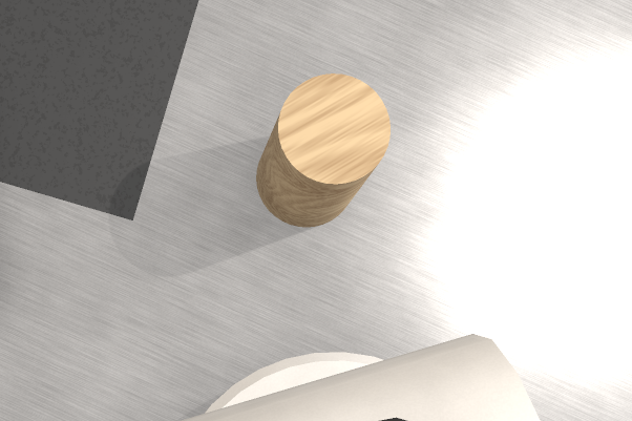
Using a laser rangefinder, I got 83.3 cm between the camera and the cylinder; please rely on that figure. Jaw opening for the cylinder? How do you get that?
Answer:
Depth = 83.3 cm (given)
Opposite edges: (273, 130), (371, 172)
Apparent size = √((371 − 273)² + (172 − 130)²) = 107 px
Focal length ≈ 1690 px
Real size = depth × apparent size / focal length = 83.3 × 107 / 1690 = 5.3 cm
